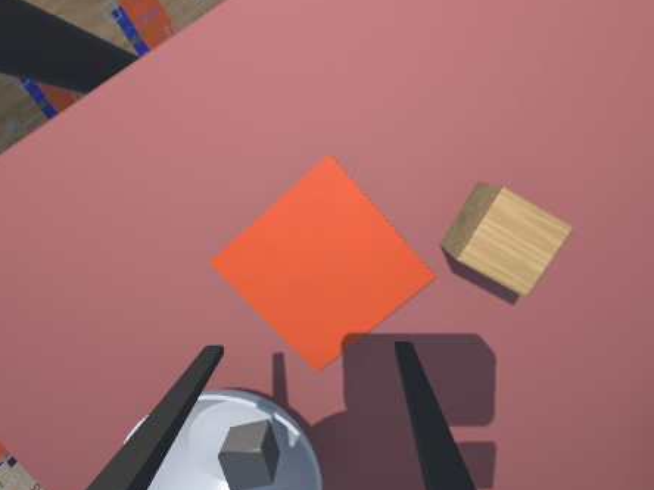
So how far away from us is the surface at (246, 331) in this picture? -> Close to 27.9 cm.
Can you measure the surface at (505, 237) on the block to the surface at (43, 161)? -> Looks like 28.4 cm.
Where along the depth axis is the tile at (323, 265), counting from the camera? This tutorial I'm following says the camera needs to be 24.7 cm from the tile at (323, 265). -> 25.9 cm or so.
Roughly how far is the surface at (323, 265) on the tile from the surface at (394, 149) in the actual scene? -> About 8.7 cm apart.
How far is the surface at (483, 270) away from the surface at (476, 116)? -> About 9.7 cm, straight-line.
